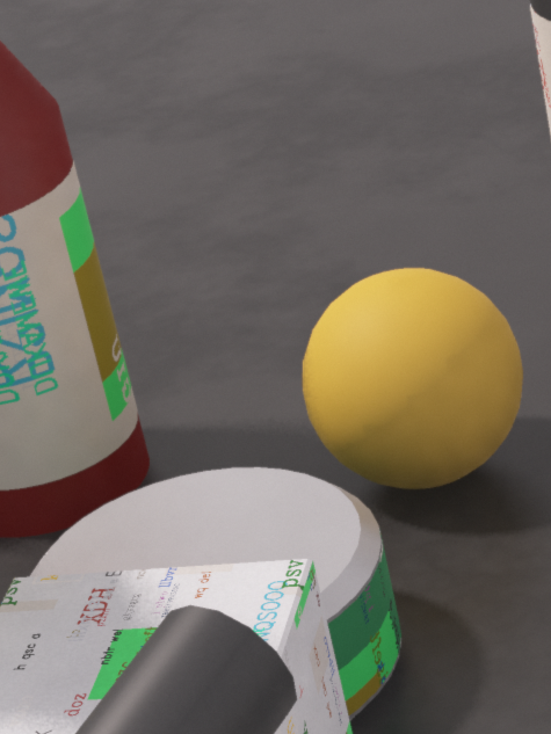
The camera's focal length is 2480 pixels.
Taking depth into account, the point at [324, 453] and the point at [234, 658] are 0.342 meters apart.
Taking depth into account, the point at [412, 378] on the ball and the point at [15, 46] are 0.466 meters apart.
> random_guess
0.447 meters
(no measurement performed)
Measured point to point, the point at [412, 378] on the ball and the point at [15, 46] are 0.466 meters apart.
